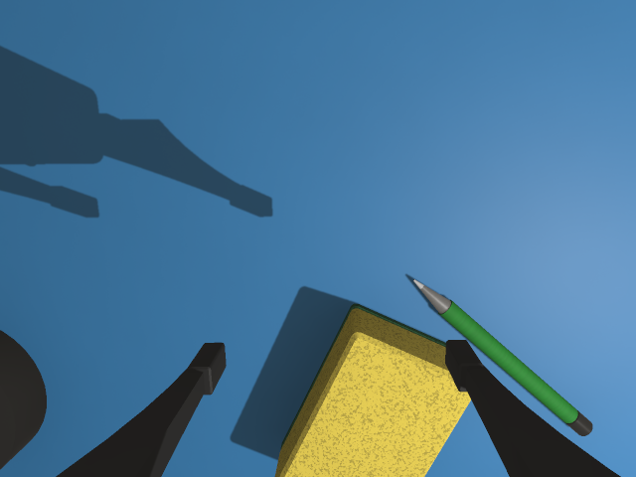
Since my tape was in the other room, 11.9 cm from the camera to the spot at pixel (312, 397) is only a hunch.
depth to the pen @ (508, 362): 21.9 cm.
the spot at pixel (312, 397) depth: 21.9 cm.
